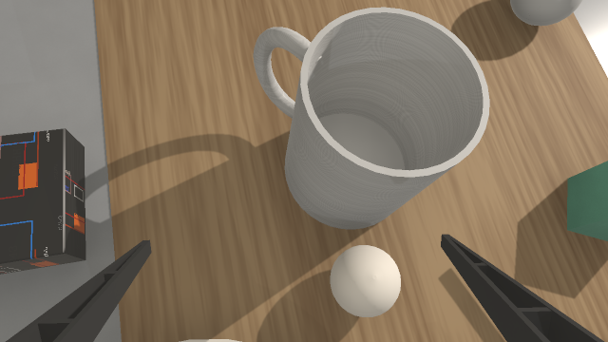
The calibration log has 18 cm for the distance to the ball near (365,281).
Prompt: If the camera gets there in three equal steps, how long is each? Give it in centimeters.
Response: 6 cm

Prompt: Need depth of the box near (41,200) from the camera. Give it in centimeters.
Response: 18.6 cm

